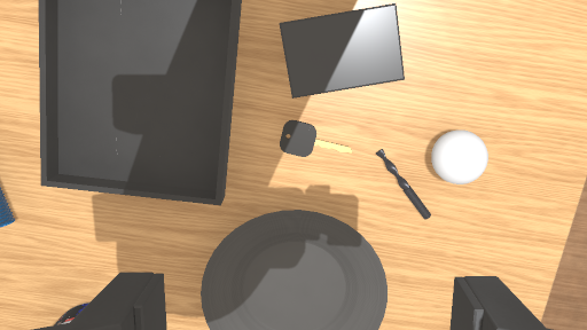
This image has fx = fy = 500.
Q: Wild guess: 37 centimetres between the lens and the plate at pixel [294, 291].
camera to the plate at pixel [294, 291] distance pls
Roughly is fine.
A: 44 centimetres.
